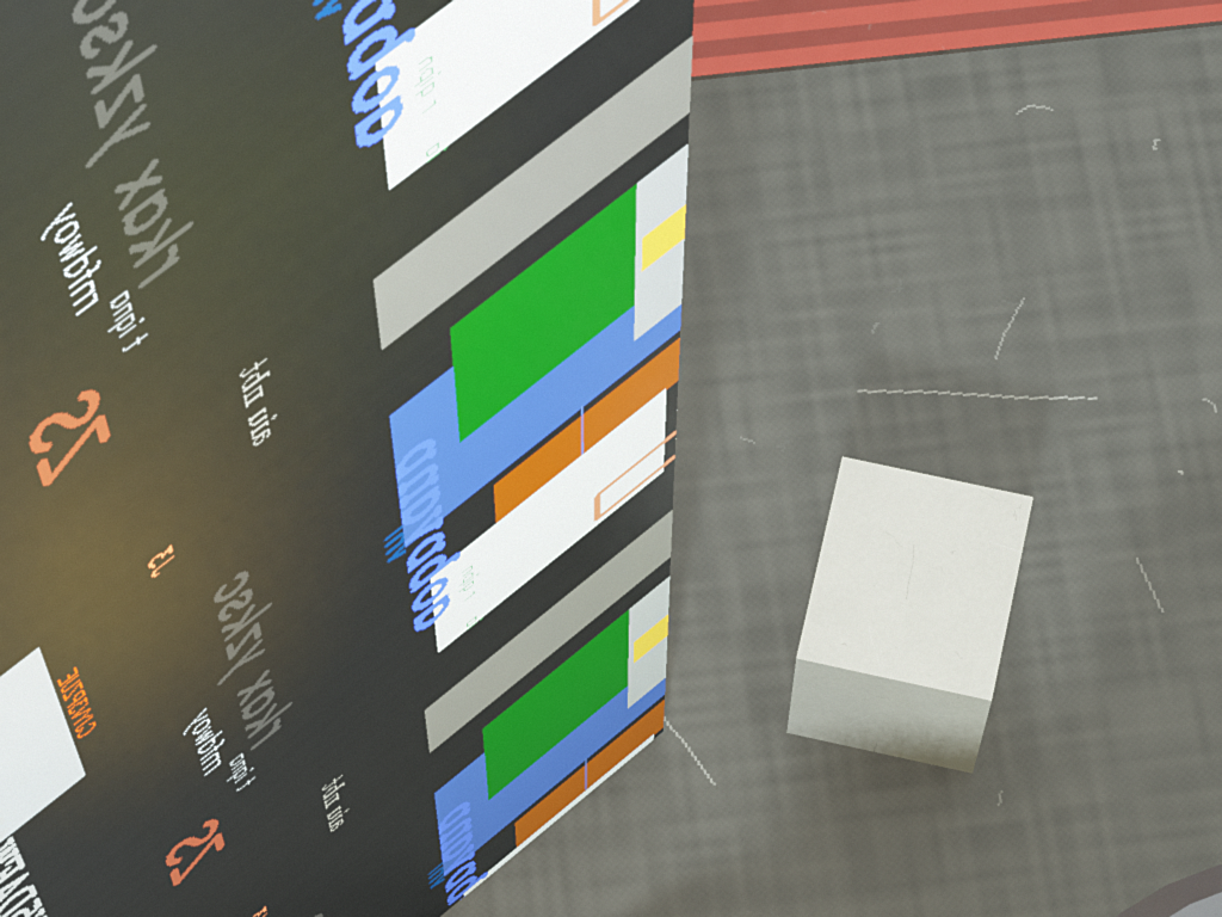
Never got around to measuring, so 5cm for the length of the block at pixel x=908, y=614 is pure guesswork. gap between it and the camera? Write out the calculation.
True size ≈ 4.2 cm
Edges: (878, 753), (937, 476)
Size in the image = √((937 − 878)² + (753 − 476)²) = 283 px
Focal length ≈ 3800 px
Depth = focal length × true size ÷ size in the image = 3800 × 4.2 ÷ 283 = 56.4 cm
